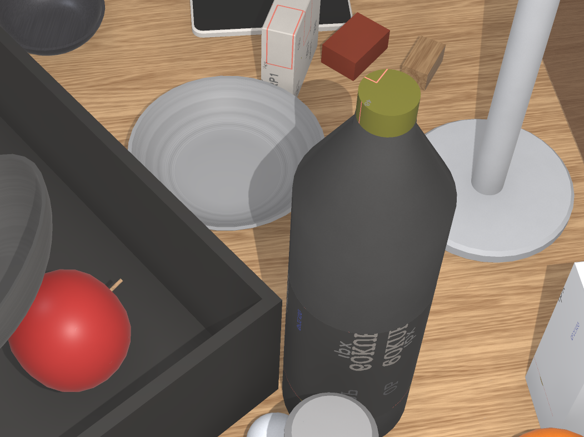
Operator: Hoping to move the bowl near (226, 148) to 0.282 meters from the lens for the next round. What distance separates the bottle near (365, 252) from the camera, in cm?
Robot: 57.6 cm
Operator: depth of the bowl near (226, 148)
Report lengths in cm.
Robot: 91 cm
